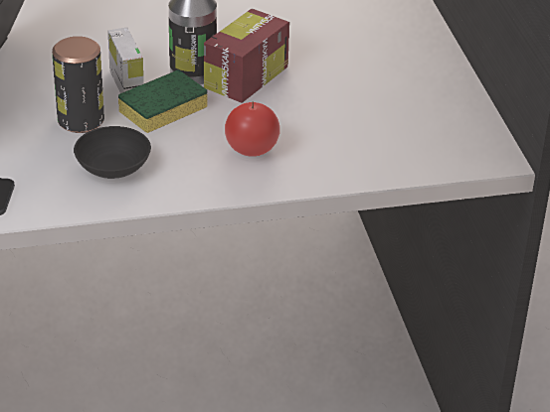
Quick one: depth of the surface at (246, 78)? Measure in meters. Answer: about 2.06 m
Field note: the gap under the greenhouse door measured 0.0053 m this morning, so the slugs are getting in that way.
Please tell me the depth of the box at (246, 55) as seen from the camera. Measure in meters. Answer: about 2.04 m
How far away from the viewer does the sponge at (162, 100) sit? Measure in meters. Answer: about 2.03 m
